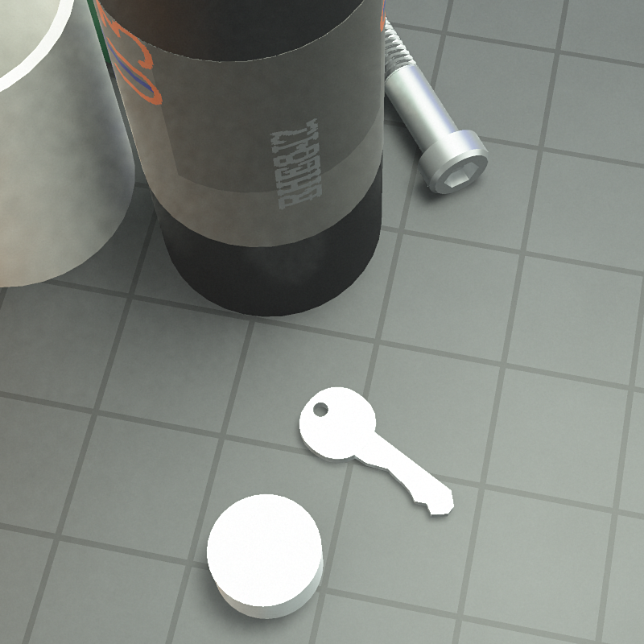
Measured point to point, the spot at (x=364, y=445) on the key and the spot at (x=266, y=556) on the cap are 4 centimetres apart.
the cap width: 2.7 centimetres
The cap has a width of 2.7 centimetres.
